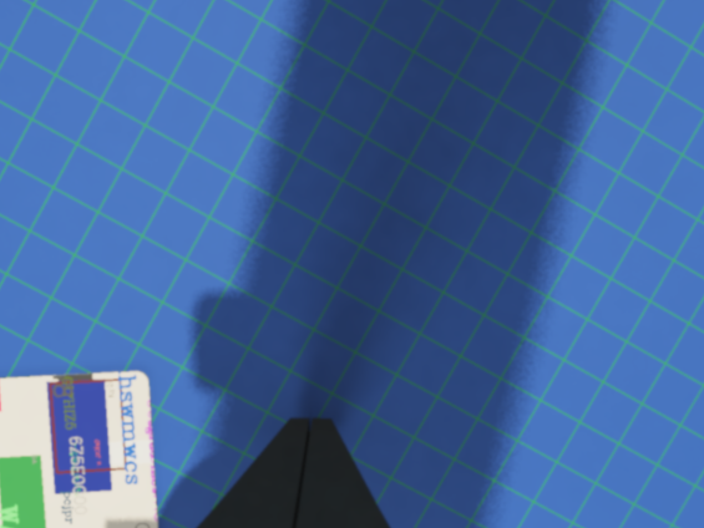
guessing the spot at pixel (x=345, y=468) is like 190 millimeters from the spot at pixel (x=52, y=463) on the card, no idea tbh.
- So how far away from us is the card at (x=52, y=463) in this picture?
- 147 millimeters
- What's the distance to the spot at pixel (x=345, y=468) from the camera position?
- 123 millimeters
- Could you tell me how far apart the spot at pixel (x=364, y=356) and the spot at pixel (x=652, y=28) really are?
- 119 millimeters
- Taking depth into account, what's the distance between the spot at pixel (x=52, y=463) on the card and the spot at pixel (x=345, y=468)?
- 83 millimeters
